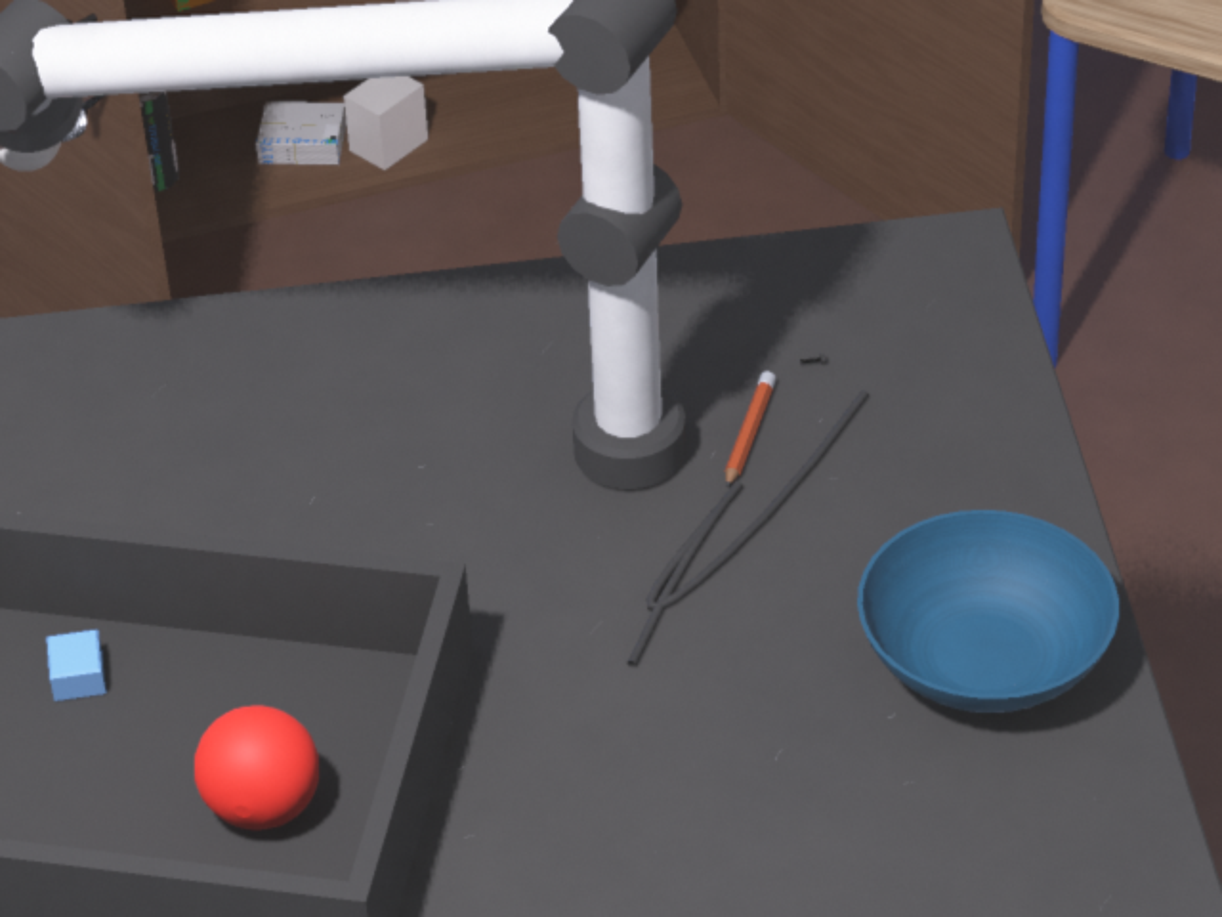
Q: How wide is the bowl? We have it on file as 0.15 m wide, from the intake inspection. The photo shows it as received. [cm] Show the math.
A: Actual span = 15.0 cm (as stated)
So the width is 15.0 cm.
